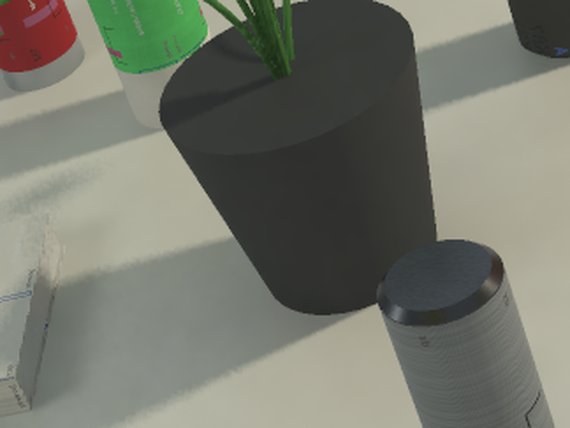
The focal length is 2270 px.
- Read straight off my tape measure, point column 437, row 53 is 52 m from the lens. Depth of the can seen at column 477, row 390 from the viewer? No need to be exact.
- 37 inches
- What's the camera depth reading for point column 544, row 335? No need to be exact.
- 43 inches
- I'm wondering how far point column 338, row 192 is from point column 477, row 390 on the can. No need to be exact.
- 8 inches
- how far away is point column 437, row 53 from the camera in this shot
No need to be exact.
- It looks closer to 52 inches, so I'd double-check that 52 m.
